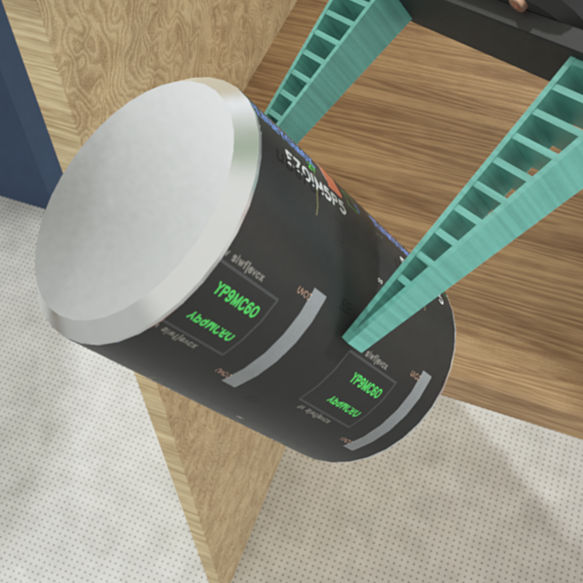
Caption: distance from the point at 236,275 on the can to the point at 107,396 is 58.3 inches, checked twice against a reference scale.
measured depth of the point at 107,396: 63.6 inches
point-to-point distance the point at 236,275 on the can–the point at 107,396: 58.3 inches
